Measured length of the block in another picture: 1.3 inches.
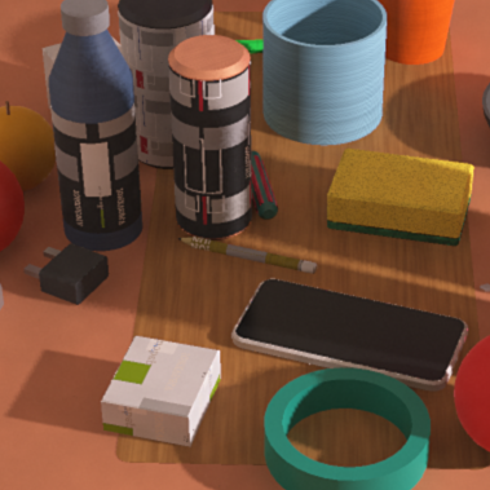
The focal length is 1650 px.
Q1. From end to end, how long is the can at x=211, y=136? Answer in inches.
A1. 5.5

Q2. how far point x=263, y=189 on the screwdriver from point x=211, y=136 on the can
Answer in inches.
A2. 3.6

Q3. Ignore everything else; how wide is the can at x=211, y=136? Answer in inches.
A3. 2

